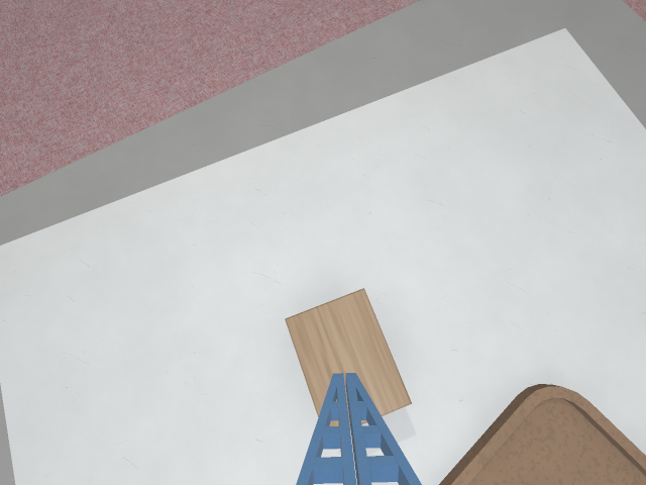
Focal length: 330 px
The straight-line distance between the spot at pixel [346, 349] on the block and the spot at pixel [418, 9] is 0.334m.
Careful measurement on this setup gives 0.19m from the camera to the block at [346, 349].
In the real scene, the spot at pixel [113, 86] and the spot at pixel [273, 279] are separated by 1.591m, point to point.
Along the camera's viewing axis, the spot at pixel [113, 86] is 1.412m out.
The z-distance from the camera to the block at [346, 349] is 0.19m.
